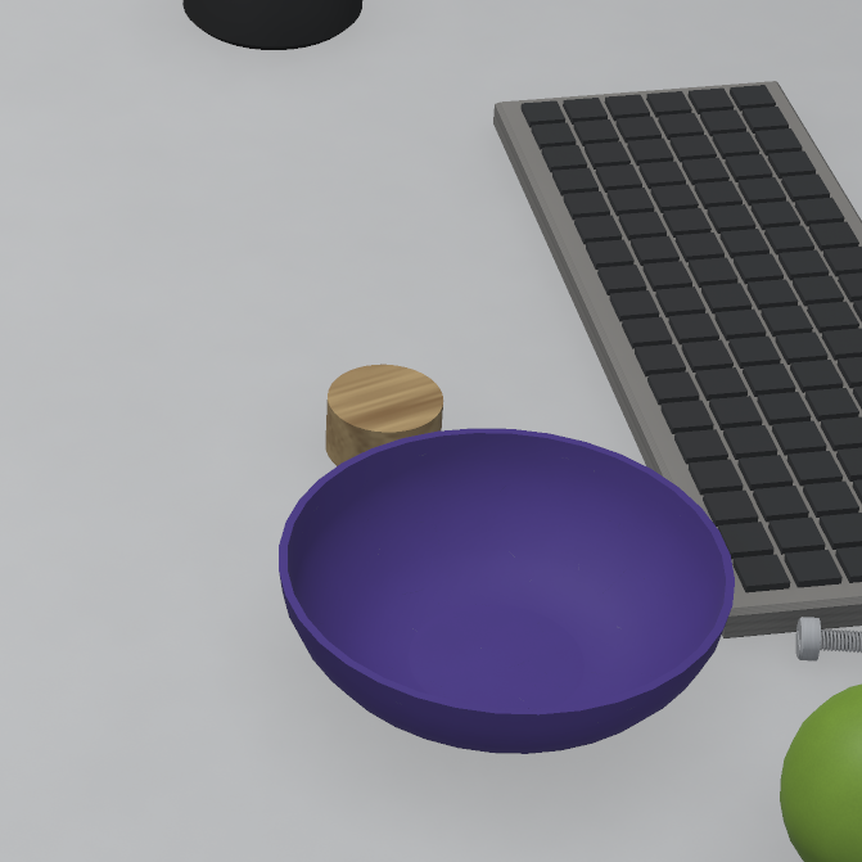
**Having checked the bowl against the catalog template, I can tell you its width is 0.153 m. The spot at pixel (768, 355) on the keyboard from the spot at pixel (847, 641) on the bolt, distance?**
It comes to 0.163 m.

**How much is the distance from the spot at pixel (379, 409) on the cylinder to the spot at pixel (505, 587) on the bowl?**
Straight line: 0.095 m.

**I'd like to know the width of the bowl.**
0.153 m wide.

